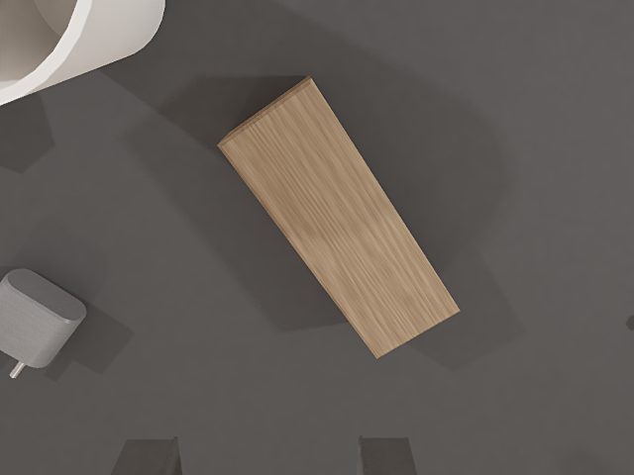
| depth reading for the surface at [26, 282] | 231 mm |
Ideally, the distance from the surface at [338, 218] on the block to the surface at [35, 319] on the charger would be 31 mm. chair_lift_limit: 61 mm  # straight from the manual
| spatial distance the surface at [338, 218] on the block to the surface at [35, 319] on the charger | 154 mm |
